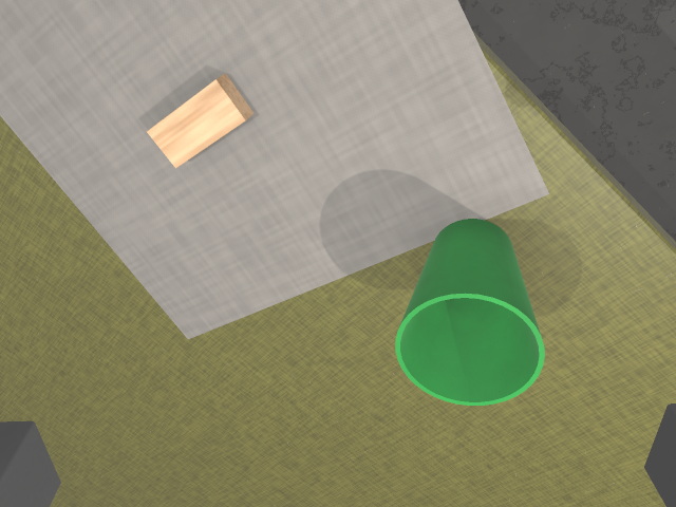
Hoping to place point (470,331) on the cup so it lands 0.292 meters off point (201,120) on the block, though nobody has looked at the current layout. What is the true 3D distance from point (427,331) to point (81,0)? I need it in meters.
It's about 0.329 meters.
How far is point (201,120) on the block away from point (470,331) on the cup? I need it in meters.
About 0.241 meters, straight-line.
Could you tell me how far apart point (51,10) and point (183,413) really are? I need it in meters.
0.401 meters or so.
